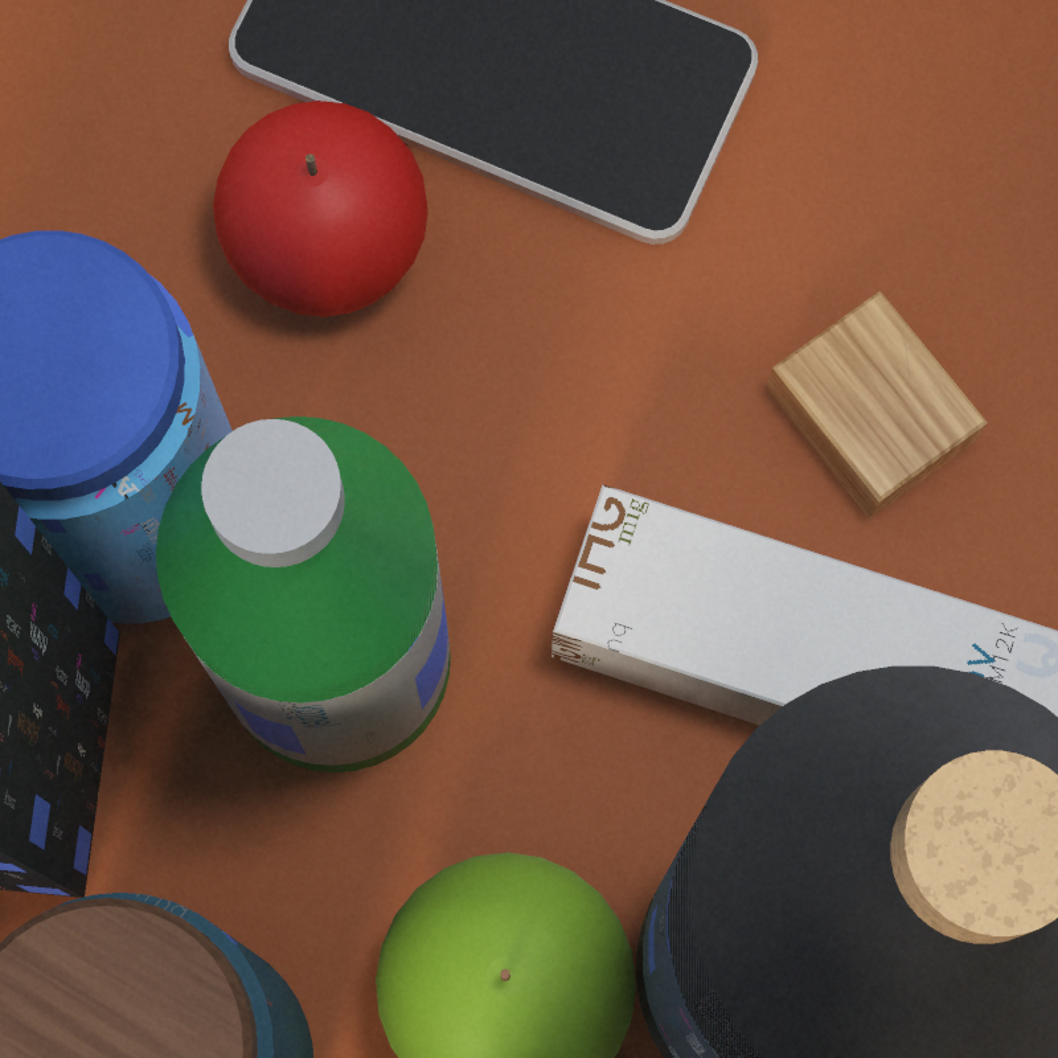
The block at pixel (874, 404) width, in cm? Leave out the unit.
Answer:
4.3
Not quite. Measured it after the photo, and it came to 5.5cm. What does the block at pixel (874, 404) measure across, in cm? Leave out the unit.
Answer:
5.5
